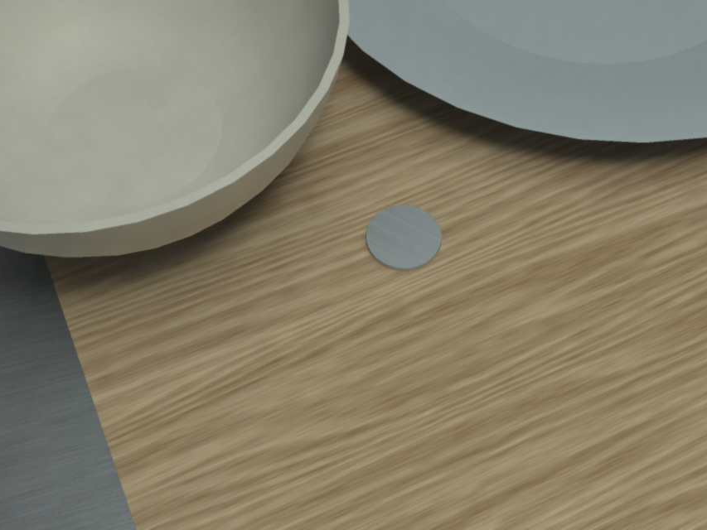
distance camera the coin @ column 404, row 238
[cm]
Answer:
about 31 centimetres
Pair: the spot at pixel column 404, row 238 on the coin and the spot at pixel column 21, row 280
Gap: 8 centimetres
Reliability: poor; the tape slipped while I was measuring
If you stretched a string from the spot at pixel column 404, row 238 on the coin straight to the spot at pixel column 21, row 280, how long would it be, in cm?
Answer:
about 13 centimetres
